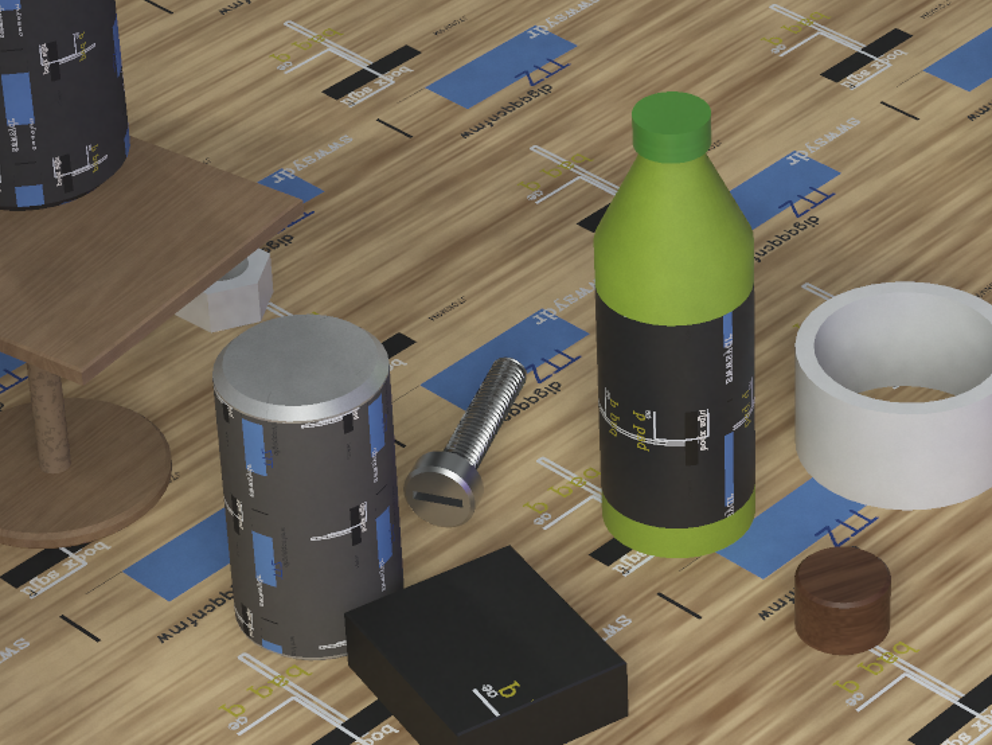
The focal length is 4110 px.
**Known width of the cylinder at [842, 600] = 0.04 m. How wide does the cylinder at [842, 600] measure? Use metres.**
0.04

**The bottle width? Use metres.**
0.07

